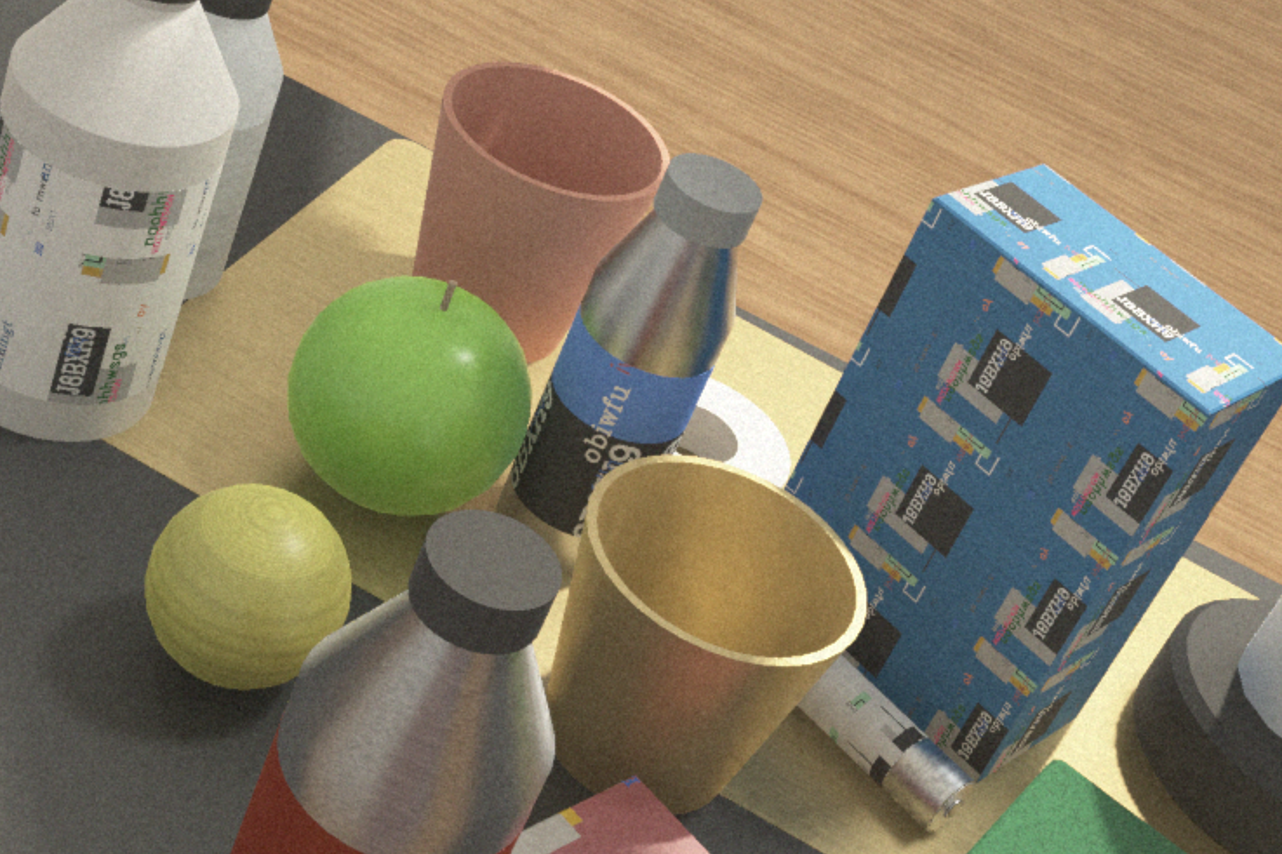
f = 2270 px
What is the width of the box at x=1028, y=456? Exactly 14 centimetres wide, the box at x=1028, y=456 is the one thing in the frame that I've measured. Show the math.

Actual size = 14.0 cm (given)
So the width is 14.0 cm.
